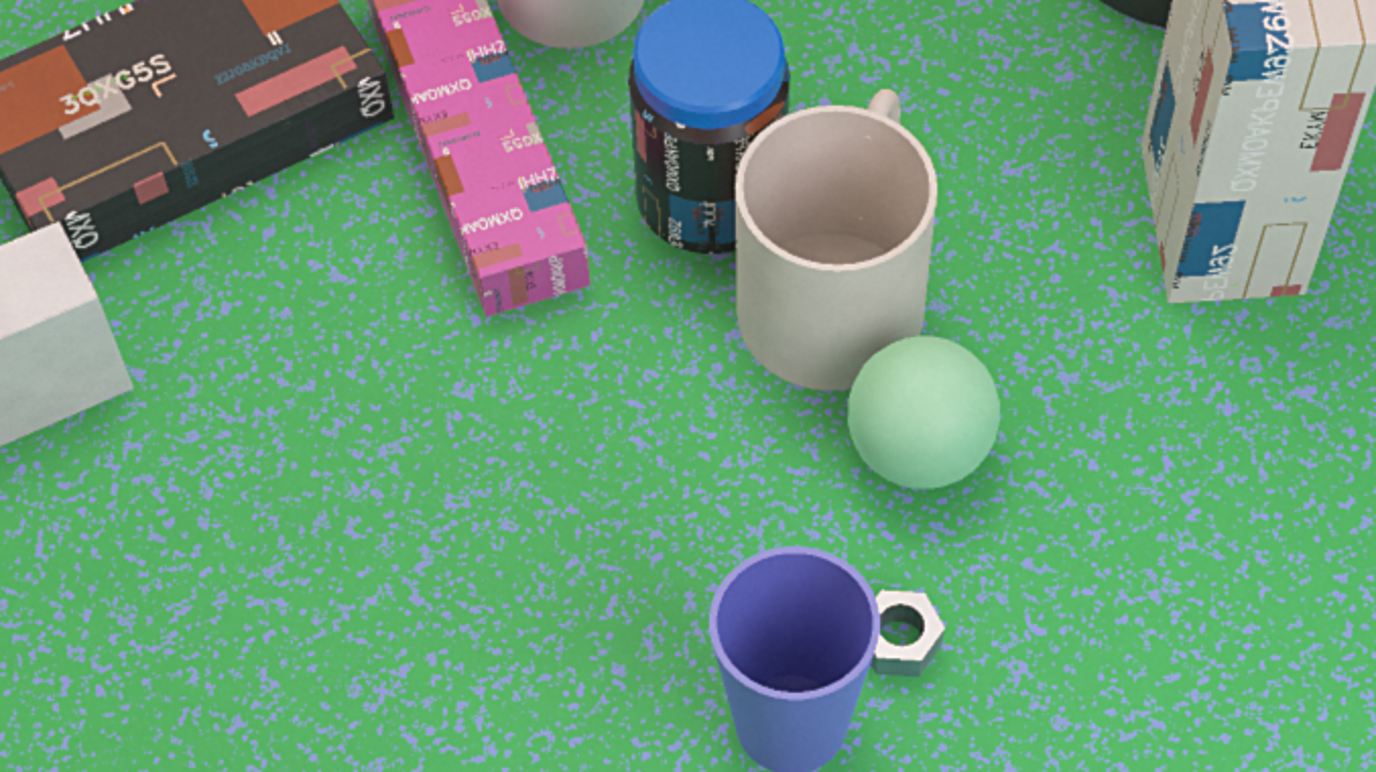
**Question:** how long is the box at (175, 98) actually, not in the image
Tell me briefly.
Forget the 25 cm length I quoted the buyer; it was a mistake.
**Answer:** It's 17.9 cm long.

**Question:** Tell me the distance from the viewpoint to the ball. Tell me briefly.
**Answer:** I'd say 113 cm.

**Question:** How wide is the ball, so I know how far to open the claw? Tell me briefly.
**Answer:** roughly 6.5 cm

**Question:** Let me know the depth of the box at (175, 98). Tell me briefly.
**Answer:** Depth: 123.2 cm.

